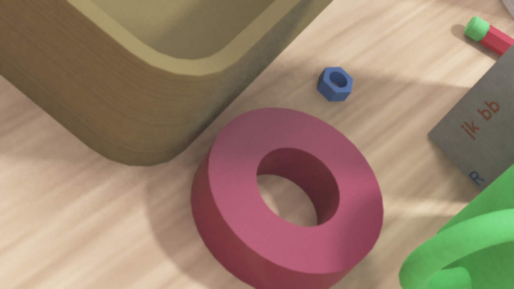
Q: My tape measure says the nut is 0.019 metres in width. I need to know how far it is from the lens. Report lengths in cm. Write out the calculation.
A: Real size = 1.9 cm (as stated)
Opposite edges: (322, 72), (347, 96)
Size in the image = sqrt((347 - 322)^2 + (96 - 72)^2) = 35 px
Focal length: about 900 px
Distance = focal length * real size / size in the image = 900 * 1.9 / 35 = 48.9 cm
